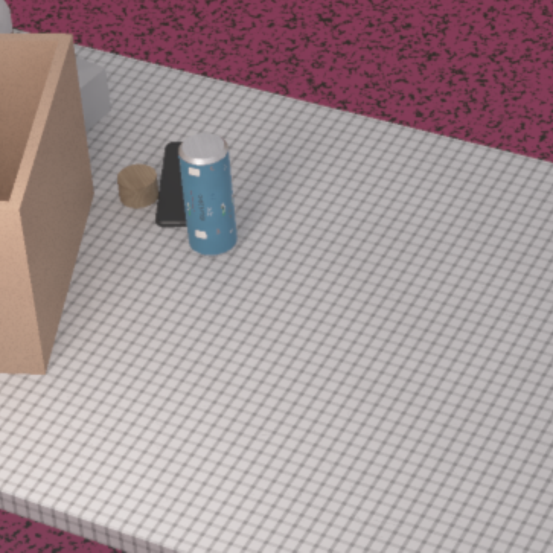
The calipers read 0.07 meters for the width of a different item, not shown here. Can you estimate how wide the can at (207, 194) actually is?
Around 0.05 meters.
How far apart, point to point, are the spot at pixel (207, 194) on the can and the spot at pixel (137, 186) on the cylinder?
Around 0.14 meters.
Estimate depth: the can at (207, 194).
Around 2.81 meters.
